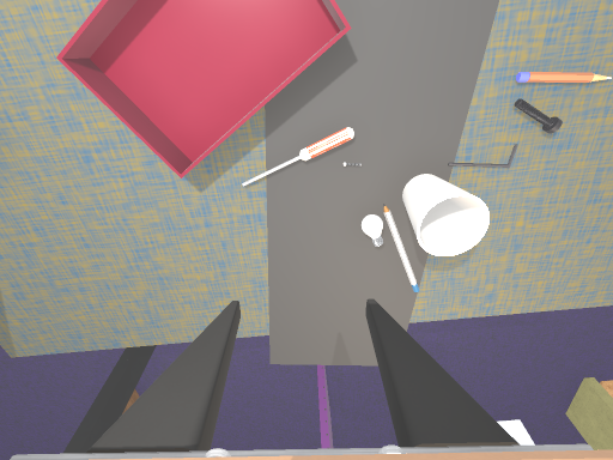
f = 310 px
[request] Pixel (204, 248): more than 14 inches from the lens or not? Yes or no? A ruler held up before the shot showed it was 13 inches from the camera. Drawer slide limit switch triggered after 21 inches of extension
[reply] No.
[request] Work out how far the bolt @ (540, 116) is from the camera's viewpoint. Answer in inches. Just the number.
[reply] 10
